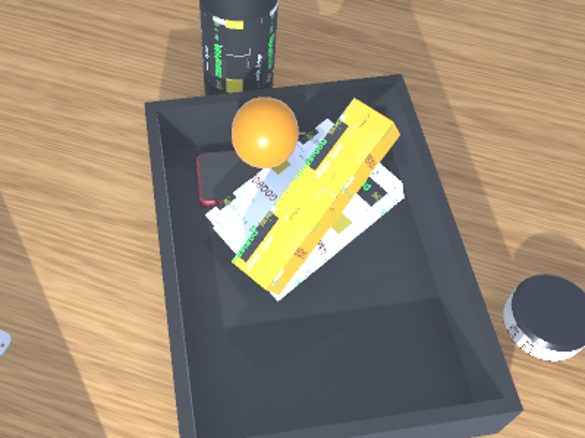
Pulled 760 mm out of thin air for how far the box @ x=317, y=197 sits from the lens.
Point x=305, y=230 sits 680 mm from the camera.
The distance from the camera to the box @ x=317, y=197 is 684 mm.
